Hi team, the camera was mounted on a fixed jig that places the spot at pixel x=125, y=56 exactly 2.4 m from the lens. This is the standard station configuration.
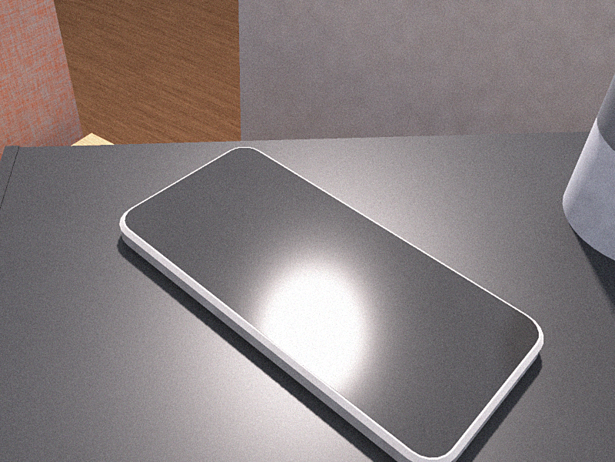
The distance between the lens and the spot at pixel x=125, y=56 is 2.4 m.
